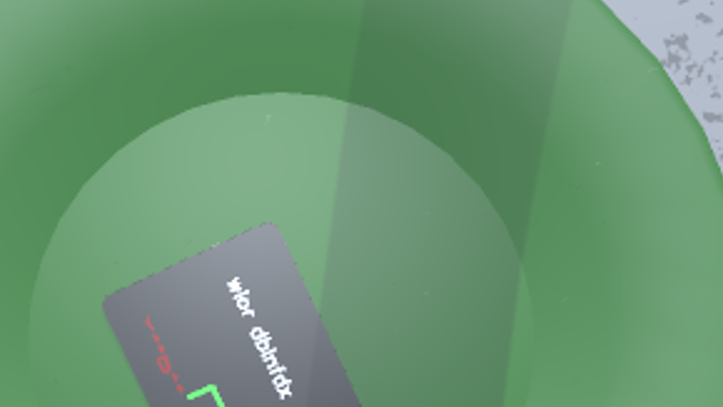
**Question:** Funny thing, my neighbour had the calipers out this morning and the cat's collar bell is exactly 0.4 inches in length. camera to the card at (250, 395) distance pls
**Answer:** approximately 12.2 inches

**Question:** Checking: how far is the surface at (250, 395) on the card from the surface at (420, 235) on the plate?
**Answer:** approximately 2.6 inches

